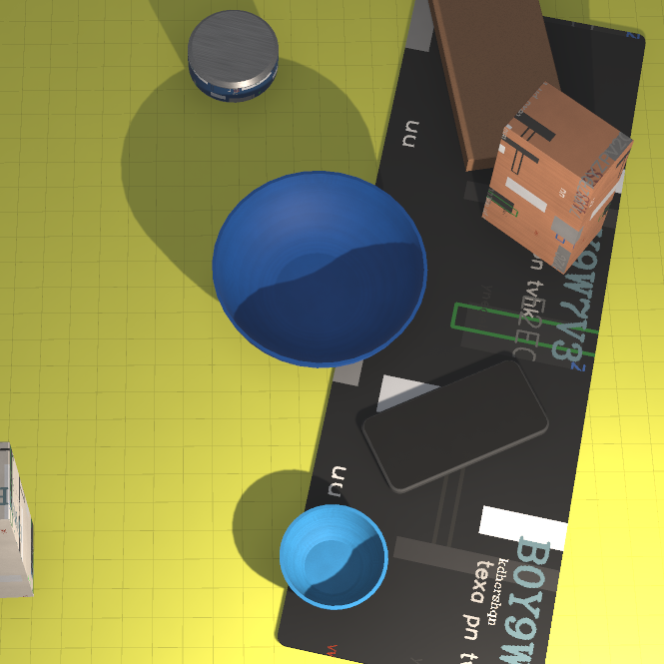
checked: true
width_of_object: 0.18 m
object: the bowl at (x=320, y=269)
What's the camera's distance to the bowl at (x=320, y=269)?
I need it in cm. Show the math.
Actual size = 18.0 cm (your figure)
Opposite edges: (246, 195), (392, 341)
Size in the image = sqrt((392 - 246)^2 + (341 - 195)^2) = 206 px
Focal length: about 2070 px
Depth = focal length * actual size / size in the image = 2070 * 18.0 / 206 = 180.9 cm
